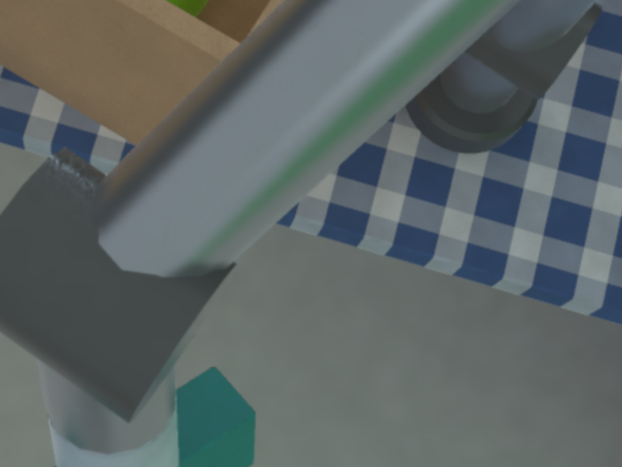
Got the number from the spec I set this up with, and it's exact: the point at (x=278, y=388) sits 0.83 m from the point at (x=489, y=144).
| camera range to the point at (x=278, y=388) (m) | 1.665 |
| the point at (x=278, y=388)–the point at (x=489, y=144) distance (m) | 0.83 |
